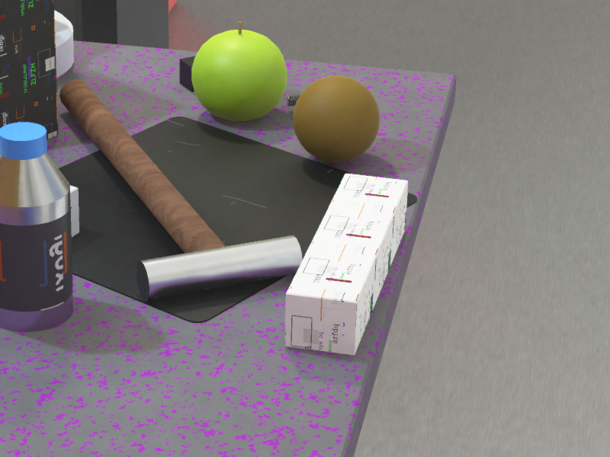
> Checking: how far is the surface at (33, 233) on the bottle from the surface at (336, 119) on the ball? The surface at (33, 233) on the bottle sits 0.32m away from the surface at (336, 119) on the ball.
Straight line: 0.32m.
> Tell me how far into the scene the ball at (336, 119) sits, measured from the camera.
The depth is 1.52m.
